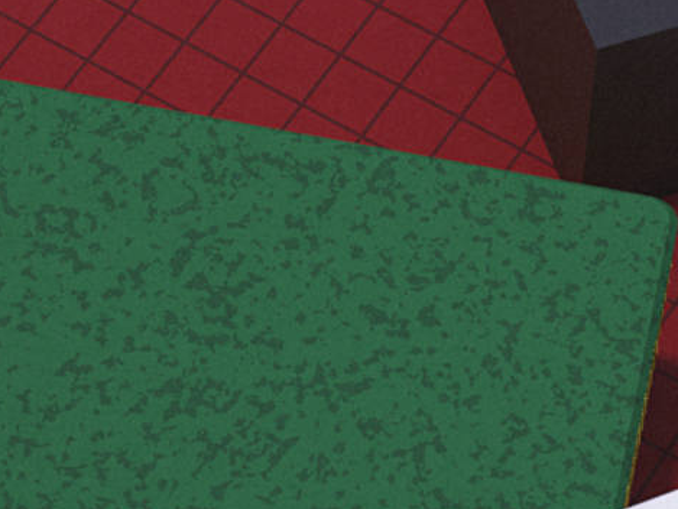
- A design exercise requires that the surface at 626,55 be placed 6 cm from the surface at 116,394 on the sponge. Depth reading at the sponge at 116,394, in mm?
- 323 mm from the camera.
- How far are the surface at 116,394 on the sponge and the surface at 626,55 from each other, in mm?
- Approximately 75 mm.
